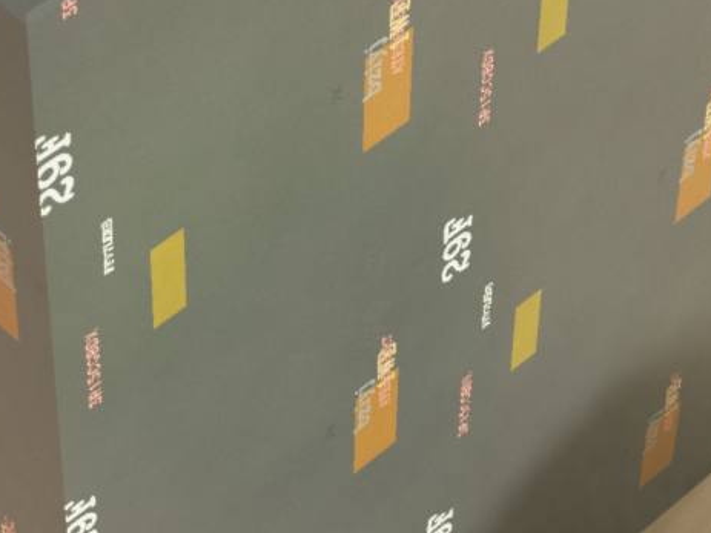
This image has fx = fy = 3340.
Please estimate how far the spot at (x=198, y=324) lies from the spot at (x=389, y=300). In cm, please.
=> 4.3cm
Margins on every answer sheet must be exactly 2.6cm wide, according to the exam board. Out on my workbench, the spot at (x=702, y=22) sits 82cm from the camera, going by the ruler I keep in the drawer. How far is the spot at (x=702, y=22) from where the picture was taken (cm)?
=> 82cm
